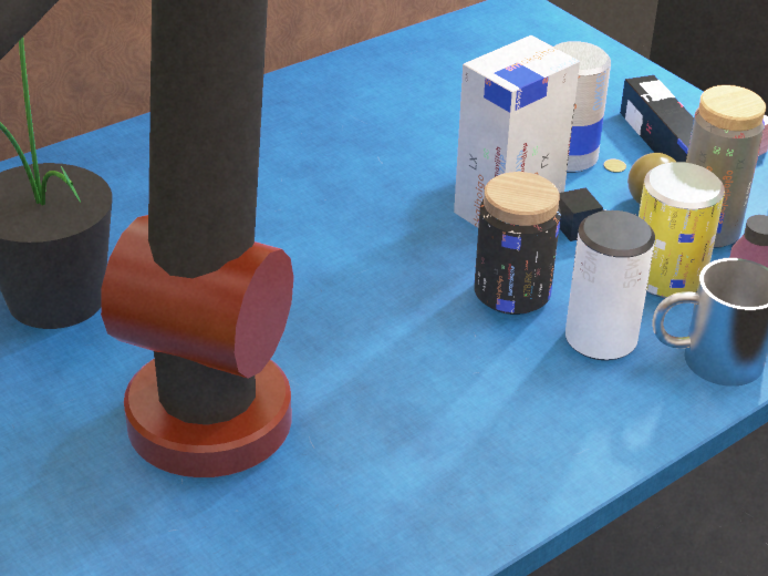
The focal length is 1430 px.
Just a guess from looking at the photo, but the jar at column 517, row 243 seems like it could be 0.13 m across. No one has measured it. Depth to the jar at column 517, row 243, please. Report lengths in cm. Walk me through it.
Physical size: about 6.9 cm
Edges: (478, 238), (555, 247)
Apparent size = sqrt((555 - 478)^2 + (247 - 238)^2) = 78 px
Distance from the camera = focal length * physical size / apparent size = 1430 * 6.9 / 78 = 126.5 cm
